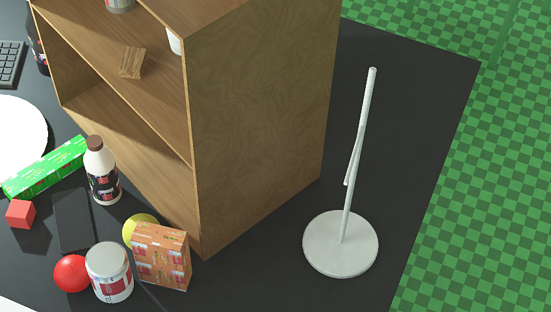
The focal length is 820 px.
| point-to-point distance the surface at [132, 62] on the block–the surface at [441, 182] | 153.5 cm. |
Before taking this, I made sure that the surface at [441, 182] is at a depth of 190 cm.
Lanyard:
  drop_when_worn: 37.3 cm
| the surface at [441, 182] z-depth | 190 cm. |
